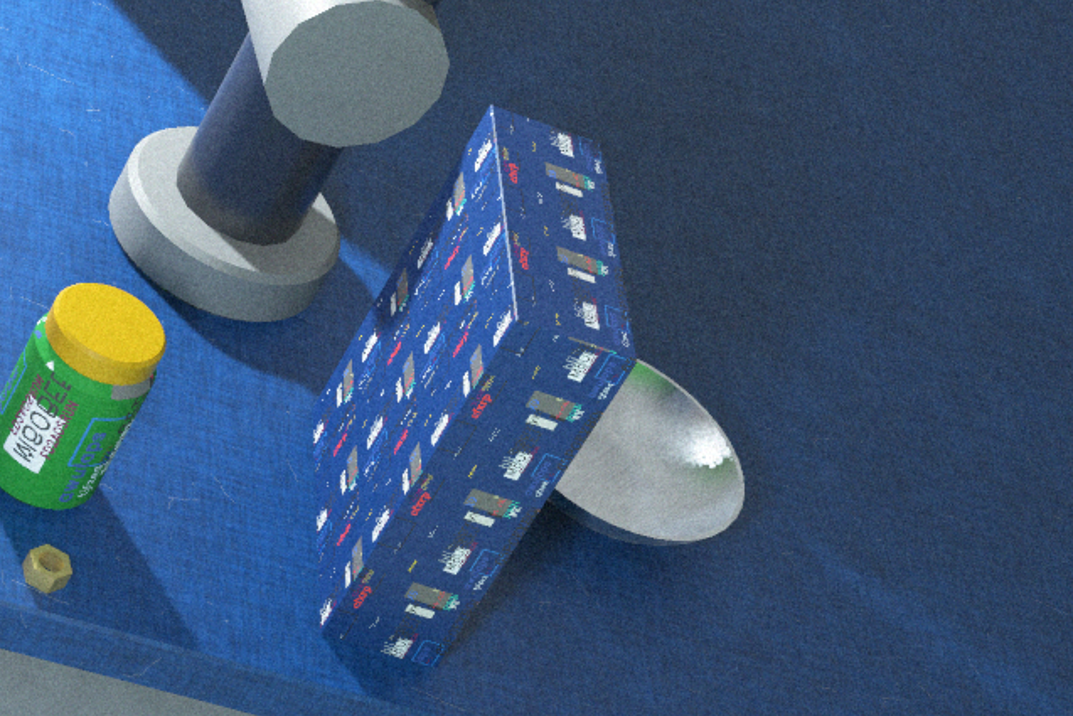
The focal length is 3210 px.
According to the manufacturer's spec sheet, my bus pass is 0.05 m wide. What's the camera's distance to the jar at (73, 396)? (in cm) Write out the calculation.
True size ≈ 5.8 cm
Edges: (16, 367), (128, 425)
Size in pixels = sqrt((128 - 16)^2 + (425 - 367)^2) = 126 px
Depth = focal length * true size / size in pixels = 3210 * 5.8 / 126 = 147.8 cm
